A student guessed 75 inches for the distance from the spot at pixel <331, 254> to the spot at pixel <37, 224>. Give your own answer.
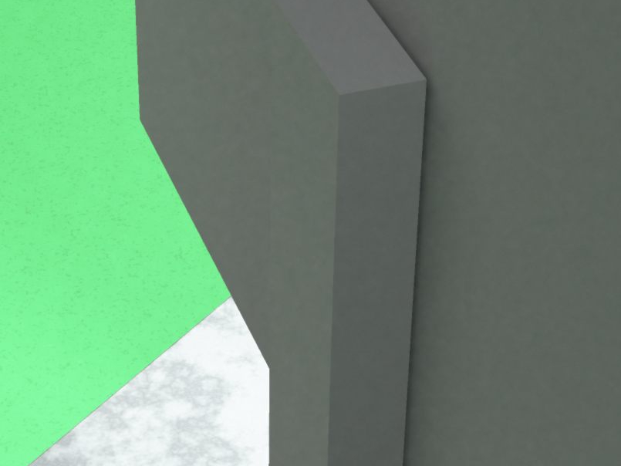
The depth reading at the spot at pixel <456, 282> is 21 inches.
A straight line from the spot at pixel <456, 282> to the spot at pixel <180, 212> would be 60 inches long.
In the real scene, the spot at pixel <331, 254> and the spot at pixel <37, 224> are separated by 59 inches, point to point.
